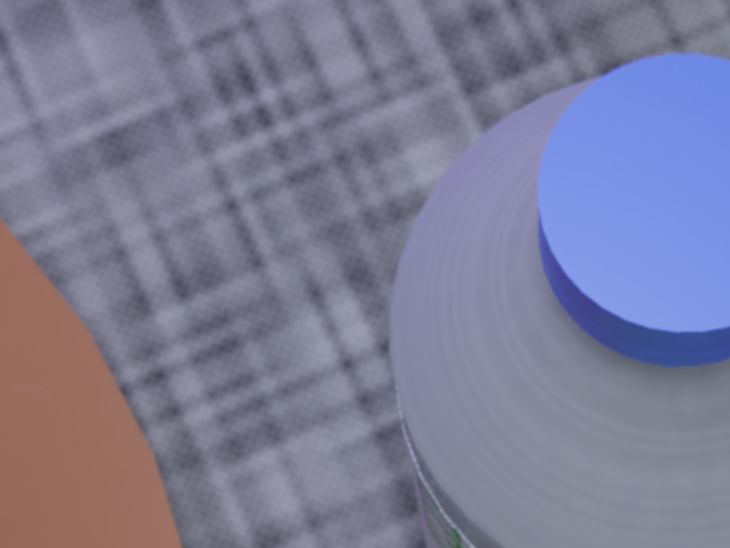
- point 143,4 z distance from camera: 46.5 centimeters
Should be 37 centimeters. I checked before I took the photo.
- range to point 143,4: 37 centimeters
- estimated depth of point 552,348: 23.8 centimeters
